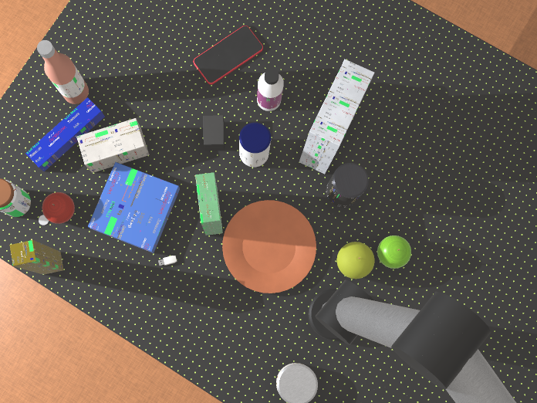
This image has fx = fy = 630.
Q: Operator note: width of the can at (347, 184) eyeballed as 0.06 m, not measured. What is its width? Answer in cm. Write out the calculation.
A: Distance ≈ 129.2 cm
Edges: (333, 173), (359, 196)
Apparent size = sqrt((359 - 333)^2 + (196 - 173)^2) = 35 px
Real size = distance * apparent size / focal length = 129.2 * 35 / 630 = 7.2 cm
